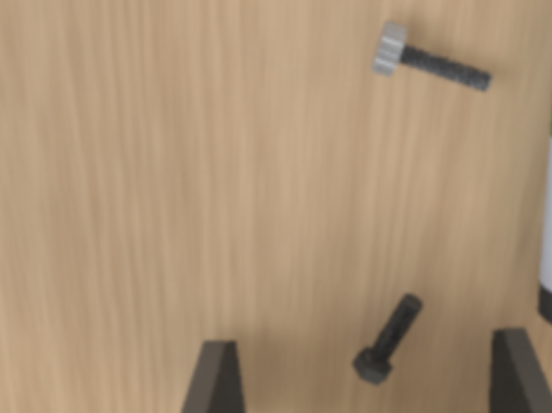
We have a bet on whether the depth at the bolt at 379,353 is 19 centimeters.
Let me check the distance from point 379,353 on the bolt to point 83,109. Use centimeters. ~7.8 centimeters
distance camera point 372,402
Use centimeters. ~16 centimeters
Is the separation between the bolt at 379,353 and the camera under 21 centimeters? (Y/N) Y
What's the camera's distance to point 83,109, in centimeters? ~13.6 centimeters
